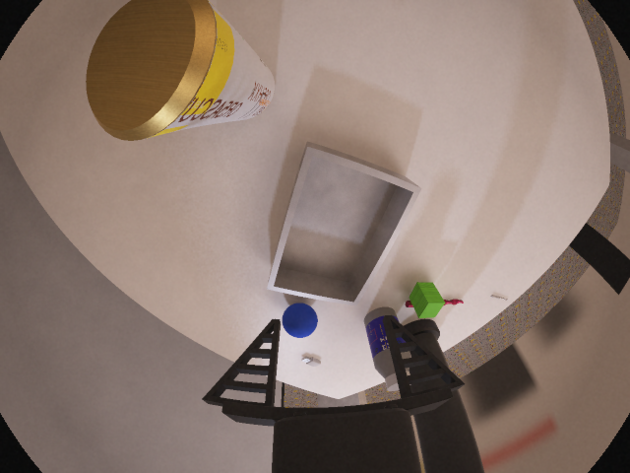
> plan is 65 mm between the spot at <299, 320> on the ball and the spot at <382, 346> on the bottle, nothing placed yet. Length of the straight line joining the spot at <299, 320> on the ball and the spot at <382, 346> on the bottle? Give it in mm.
about 103 mm
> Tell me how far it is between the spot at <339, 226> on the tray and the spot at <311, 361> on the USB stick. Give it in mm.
about 250 mm
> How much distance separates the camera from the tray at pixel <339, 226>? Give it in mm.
about 213 mm
